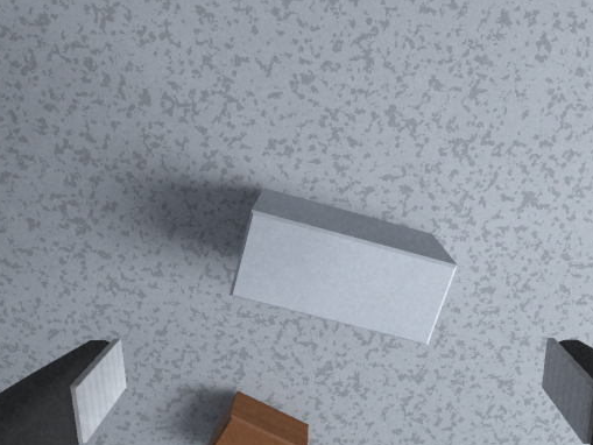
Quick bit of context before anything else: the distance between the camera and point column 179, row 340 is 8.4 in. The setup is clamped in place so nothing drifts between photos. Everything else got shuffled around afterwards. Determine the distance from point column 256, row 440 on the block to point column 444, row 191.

5.4 in.

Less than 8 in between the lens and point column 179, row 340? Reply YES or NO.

NO.

